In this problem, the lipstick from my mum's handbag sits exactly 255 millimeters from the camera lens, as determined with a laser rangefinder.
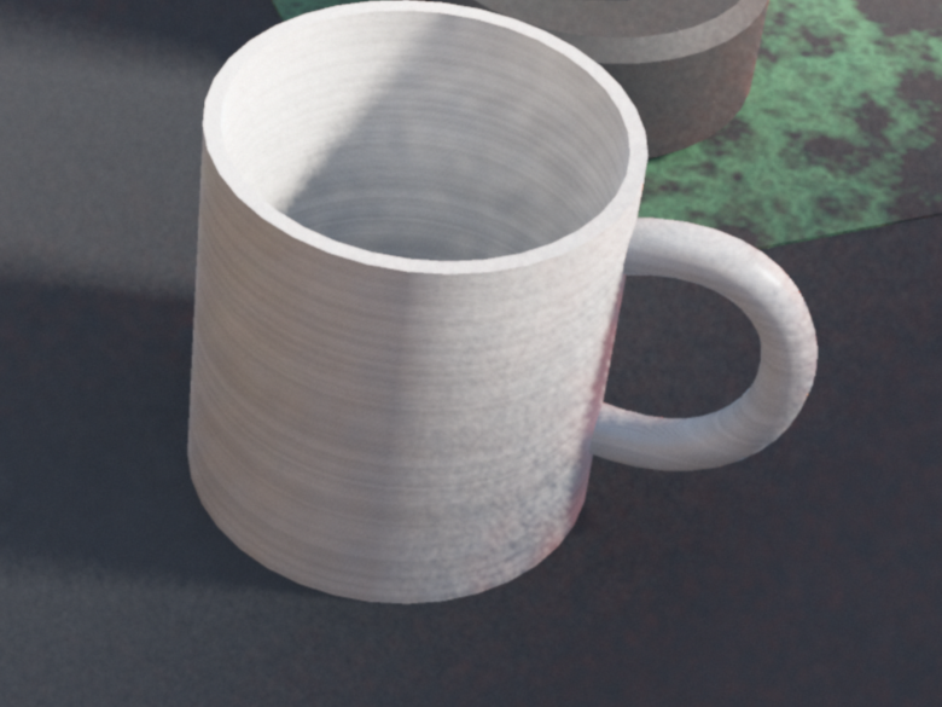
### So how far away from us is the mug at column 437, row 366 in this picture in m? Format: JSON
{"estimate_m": 0.438}

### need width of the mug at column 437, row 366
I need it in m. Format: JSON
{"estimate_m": 0.109}

